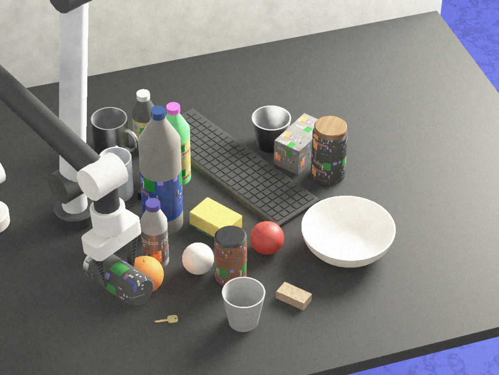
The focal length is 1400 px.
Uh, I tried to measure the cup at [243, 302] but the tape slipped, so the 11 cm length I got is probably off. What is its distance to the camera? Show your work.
True span ≈ 10.9 cm
Edge pixels: (243, 277), (243, 331)
Apparent span = 331 − 277 = 54 px
Depth = focal length × true span ÷ apparent span = 1400 × 10.9 ÷ 54 = 282.6 cm
